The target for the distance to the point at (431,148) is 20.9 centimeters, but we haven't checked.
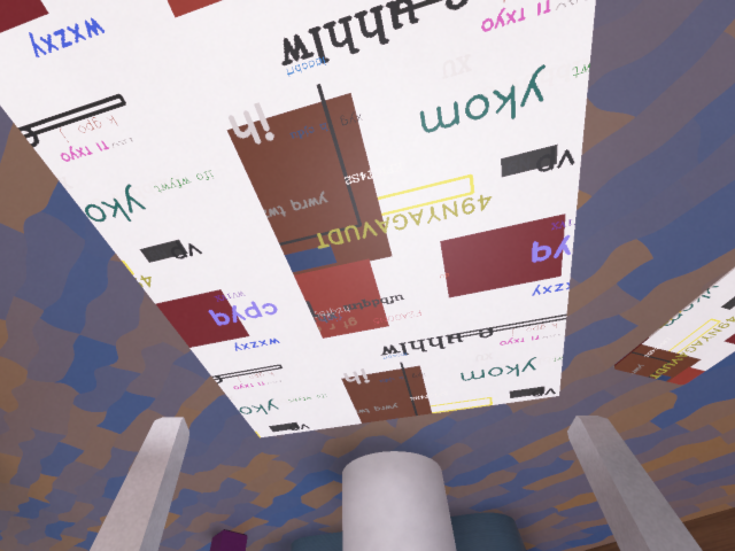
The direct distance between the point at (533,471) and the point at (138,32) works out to 39.2 centimeters.
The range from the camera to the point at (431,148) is 17.3 centimeters.
